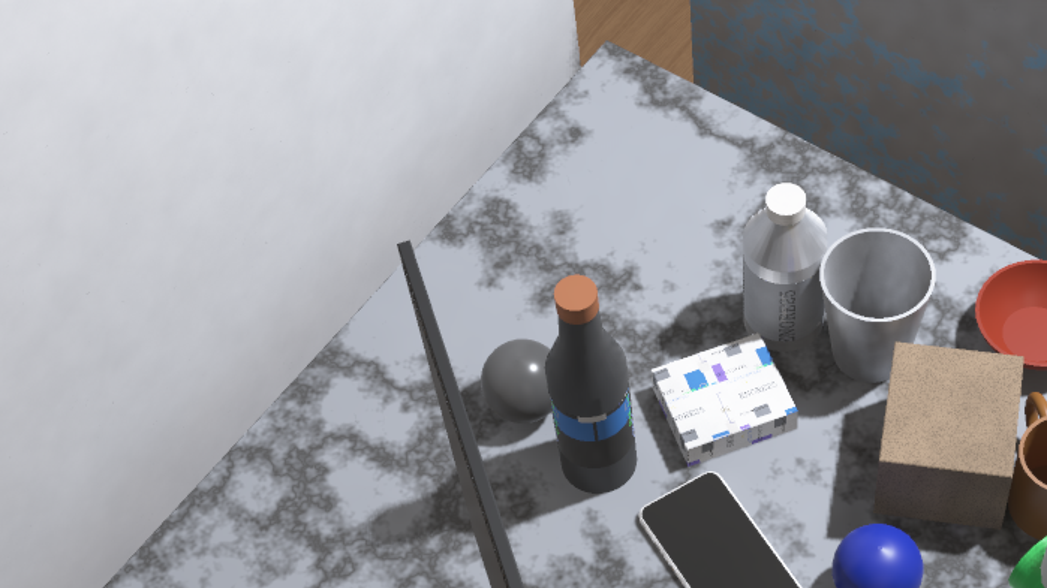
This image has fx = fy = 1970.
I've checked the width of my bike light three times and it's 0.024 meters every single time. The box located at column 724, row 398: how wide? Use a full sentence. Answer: Width-wise, the box located at column 724, row 398 comes in at 0.1 meters.
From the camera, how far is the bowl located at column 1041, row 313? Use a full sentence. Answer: Measured from the camera, the bowl located at column 1041, row 313 is 1.59 meters away.
